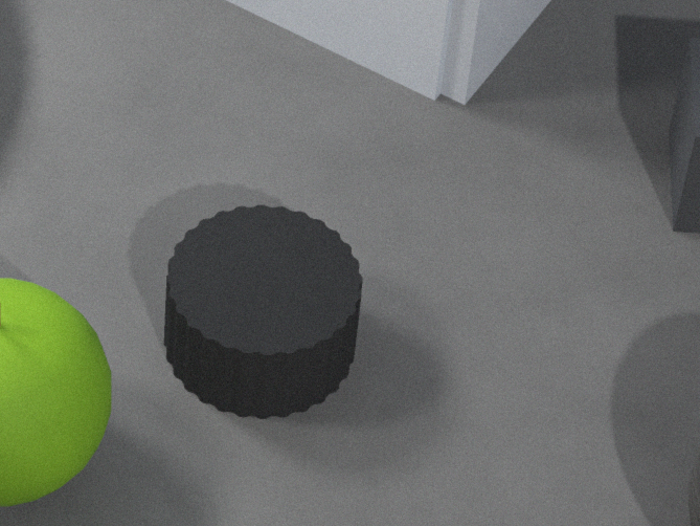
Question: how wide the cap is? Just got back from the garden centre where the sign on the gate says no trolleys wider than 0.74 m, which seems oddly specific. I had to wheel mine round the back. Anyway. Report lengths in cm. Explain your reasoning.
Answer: Depth ~ 83.8 cm
Edges: (165, 304), (358, 319)
Size in the image = sqrt((358 - 165)**2 + (319 - 304)**2) = 194 px
Focal length ~ 3090 px
Real size = depth * size in the image / focal length = 83.8 * 194 / 3090 = 5.3 cm
